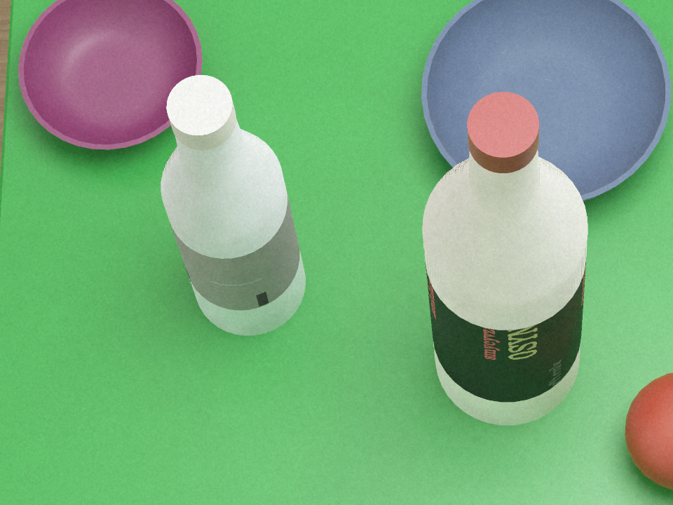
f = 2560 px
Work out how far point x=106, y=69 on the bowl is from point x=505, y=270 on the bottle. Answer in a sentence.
They're about 35.9 centimetres apart.

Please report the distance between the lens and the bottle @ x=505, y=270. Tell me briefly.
114.7 centimetres or so.

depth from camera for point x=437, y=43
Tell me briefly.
Maybe 138.1 centimetres.

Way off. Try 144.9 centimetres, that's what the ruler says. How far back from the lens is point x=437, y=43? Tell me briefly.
144.9 centimetres, as you mentioned.

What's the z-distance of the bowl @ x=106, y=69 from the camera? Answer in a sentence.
It's 149.2 centimetres away.

